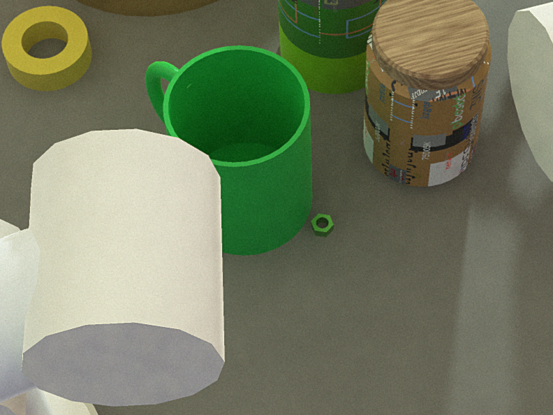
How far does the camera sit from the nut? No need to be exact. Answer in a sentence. Its depth is about 89 centimeters.
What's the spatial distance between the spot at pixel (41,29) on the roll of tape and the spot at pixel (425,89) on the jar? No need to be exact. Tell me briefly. Somewhere around 30 centimeters.
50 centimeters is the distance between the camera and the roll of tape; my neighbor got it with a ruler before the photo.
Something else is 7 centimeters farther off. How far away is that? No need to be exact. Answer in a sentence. It works out to 57 centimeters.
